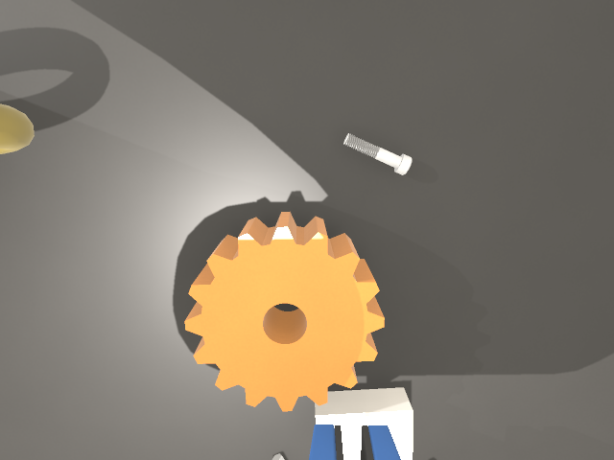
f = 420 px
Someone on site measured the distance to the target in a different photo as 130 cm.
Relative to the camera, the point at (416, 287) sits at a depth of 15 cm.
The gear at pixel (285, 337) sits 13 cm from the camera.
